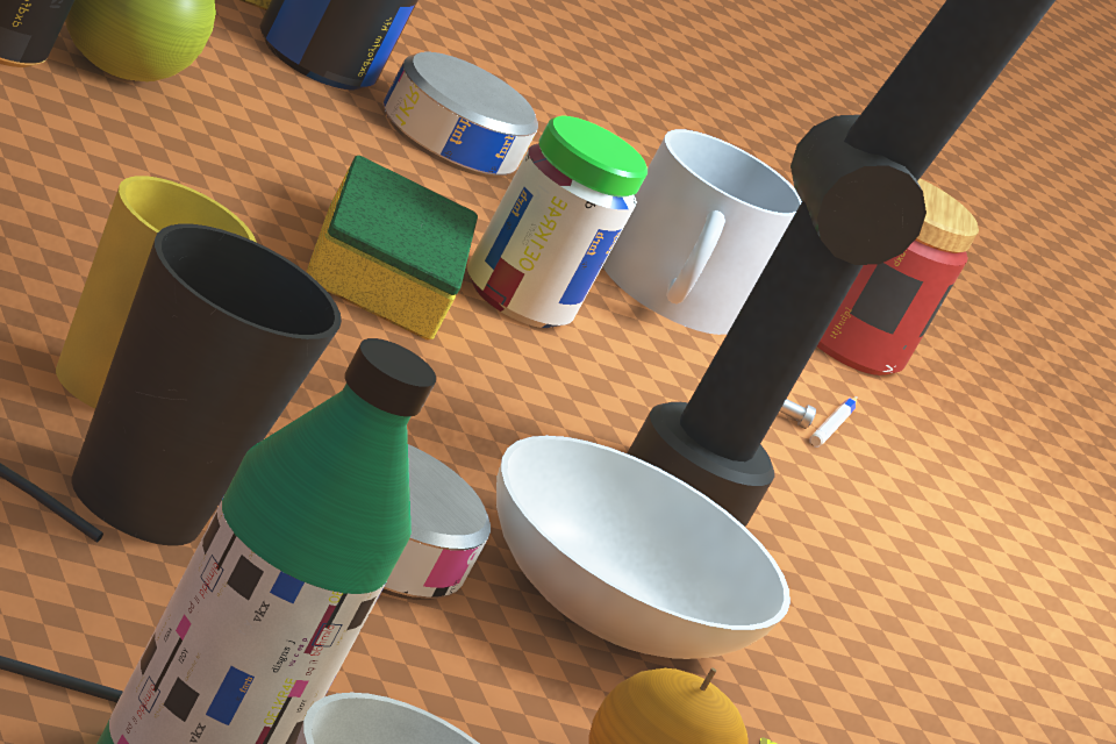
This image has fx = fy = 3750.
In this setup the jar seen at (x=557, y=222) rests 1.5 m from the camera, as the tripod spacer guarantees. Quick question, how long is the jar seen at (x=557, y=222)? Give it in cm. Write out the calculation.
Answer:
Depth = 150.0 cm (given)
Endpoints: (508, 315), (606, 130)
Apparent size = √((606 − 508)² + (315 − 130)²) = 209 px
Actual size = depth × apparent size / focal length = 150.0 × 209 / 3750 = 8.4 cm
